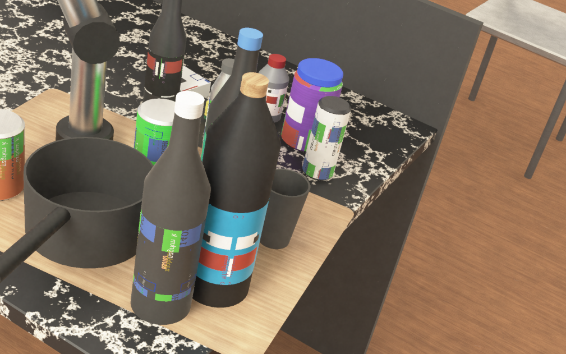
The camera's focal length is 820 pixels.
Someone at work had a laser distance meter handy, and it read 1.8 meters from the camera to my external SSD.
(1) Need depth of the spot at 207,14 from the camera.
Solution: Roughly 1.735 meters
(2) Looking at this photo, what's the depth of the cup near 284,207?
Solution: Roughly 1.117 meters
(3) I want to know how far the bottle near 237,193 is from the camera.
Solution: Roughly 0.948 meters
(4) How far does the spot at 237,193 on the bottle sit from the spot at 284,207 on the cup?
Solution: Roughly 0.18 meters
